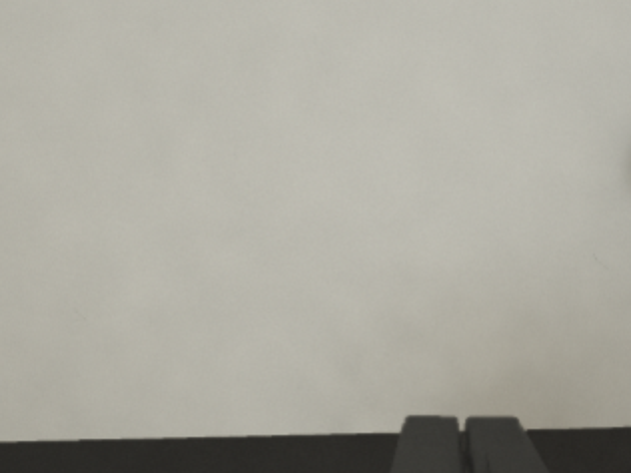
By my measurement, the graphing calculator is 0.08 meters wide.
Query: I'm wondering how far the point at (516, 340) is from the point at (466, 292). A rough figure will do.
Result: 0.02 meters
